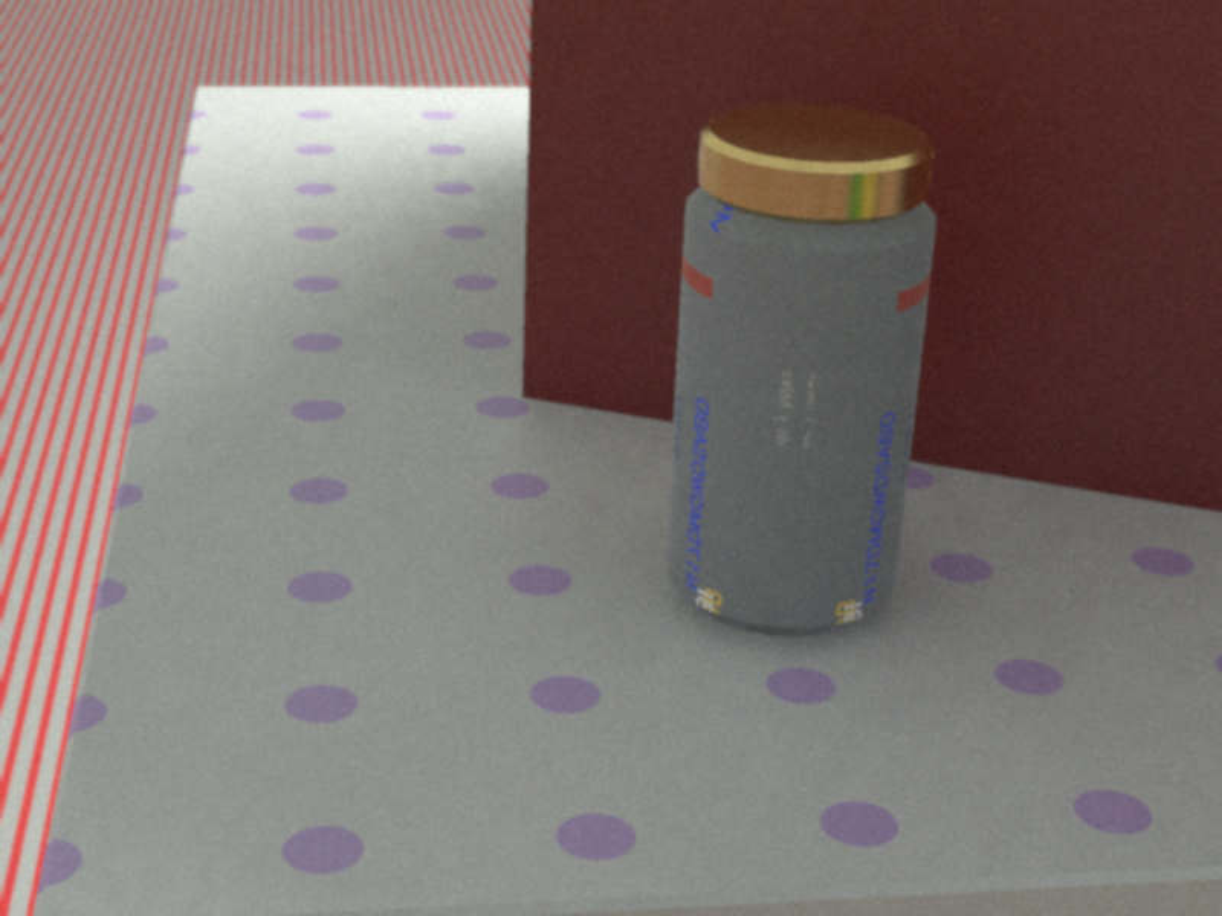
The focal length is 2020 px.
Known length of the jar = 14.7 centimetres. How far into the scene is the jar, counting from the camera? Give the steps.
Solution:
Real size = 14.7 cm (as stated)
Edge pixels: (764, 632), (823, 104)
Apparent size = sqrt((823 - 764)^2 + (632 - 104)^2) = 531 px
Distance = focal length * real size / apparent size = 2020 * 14.7 / 531 = 55.9 cm
